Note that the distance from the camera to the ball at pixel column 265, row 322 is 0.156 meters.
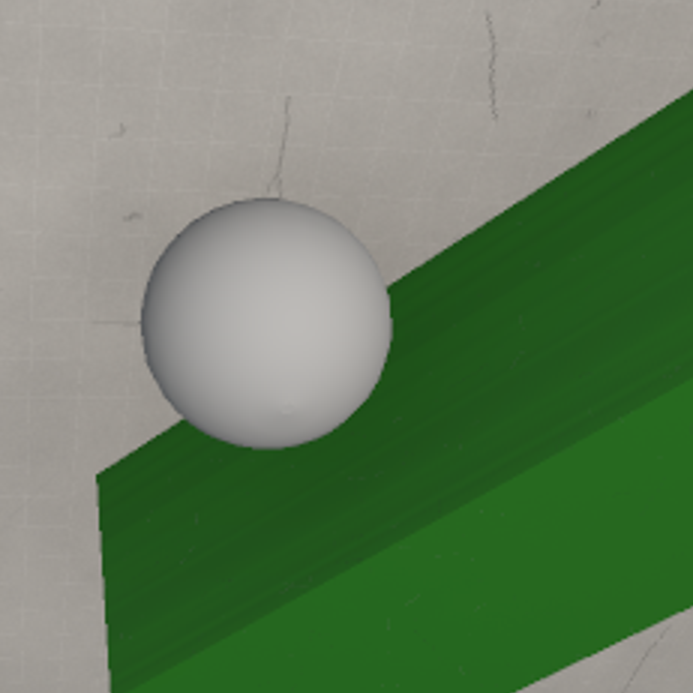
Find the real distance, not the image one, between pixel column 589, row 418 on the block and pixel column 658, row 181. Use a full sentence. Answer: The distance from pixel column 589, row 418 on the block to pixel column 658, row 181 is 0.044 meters.
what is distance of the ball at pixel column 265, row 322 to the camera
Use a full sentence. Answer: Measured from the camera, the ball at pixel column 265, row 322 is 0.156 meters away.
